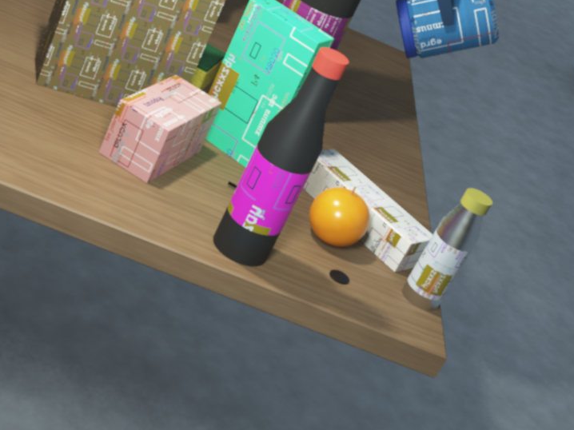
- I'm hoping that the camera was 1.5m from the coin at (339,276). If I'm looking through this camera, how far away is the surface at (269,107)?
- About 1.39m.
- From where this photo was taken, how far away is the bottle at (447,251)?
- About 1.29m.
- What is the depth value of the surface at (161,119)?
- About 1.28m.
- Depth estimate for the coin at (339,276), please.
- About 1.3m.
